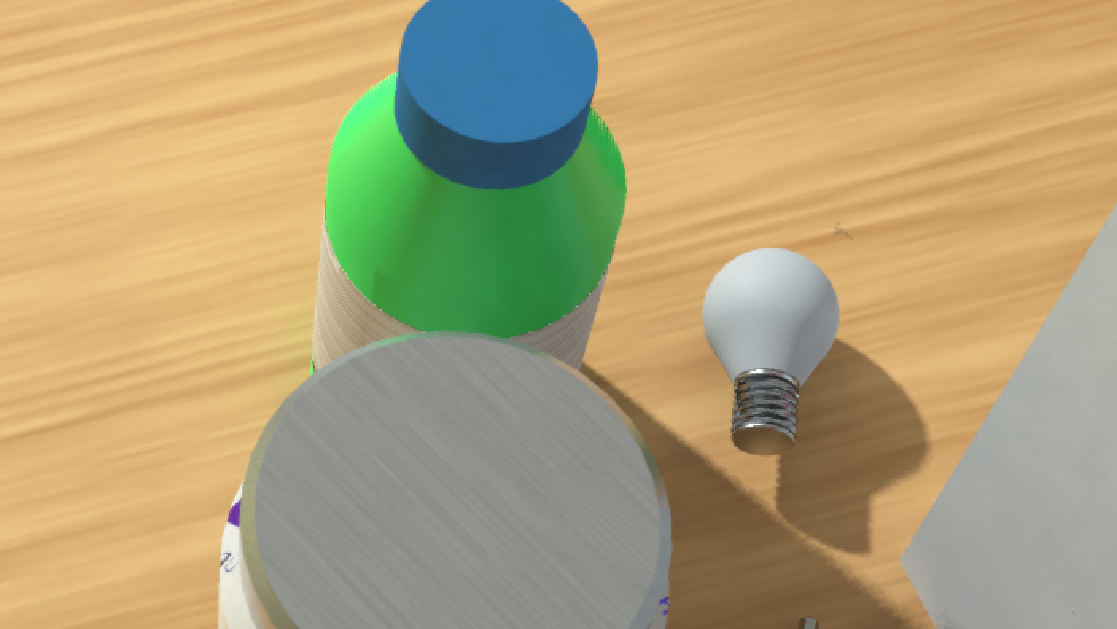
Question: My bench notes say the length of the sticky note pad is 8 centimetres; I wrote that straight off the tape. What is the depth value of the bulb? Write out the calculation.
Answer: Real span ≈ 3.2 cm
Endpoints: (754, 250), (796, 420)
Span in the image = √((796 - 754)² + (420 - 250)²) = 175 px
Focal length ≈ 2470 px
Depth = focal length · real span / span in the image = 2470 · 3.2 / 175 = 45.2 cm
